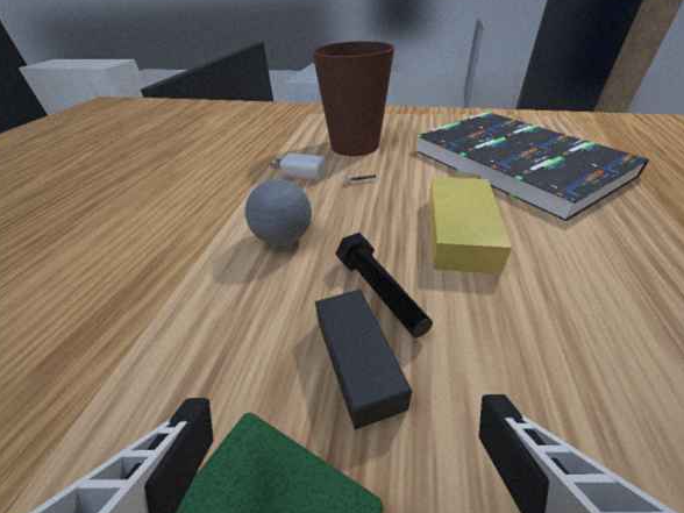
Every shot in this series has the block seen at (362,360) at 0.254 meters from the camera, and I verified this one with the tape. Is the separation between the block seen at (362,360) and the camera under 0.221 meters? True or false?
False
